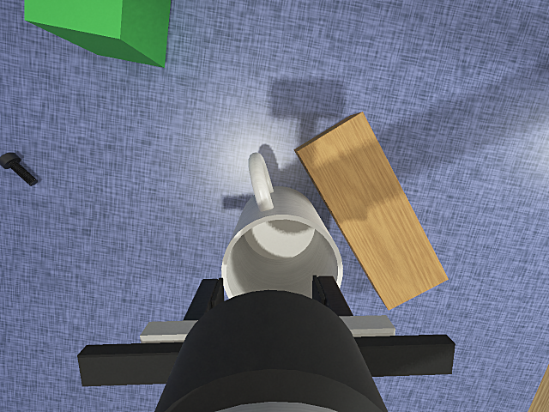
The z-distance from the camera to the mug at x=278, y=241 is 29.1 centimeters.
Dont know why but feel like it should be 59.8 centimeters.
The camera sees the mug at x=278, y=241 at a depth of 29.1 centimeters.
